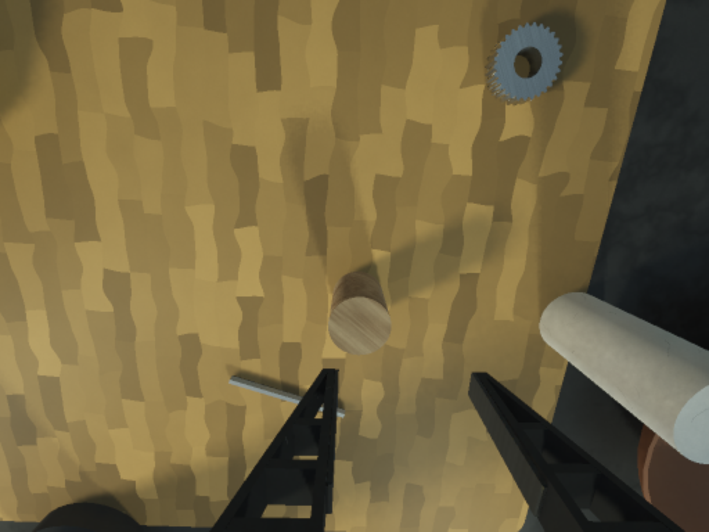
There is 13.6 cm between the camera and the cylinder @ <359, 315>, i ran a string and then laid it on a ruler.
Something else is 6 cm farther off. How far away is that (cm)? 19.6
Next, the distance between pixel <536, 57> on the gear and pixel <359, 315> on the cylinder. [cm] 14.1
